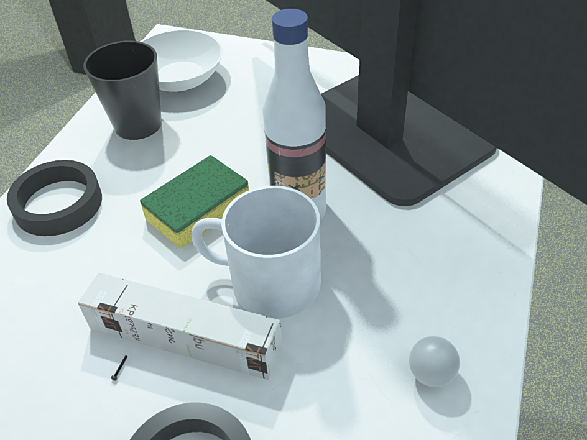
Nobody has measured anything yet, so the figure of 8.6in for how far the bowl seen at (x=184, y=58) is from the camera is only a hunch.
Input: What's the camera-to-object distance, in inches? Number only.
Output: 35.8
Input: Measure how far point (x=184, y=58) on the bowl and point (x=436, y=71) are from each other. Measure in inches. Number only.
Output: 15.6
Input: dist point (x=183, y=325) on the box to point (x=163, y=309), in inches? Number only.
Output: 1.1
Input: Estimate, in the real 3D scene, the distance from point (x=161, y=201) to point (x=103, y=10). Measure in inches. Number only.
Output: 58.8
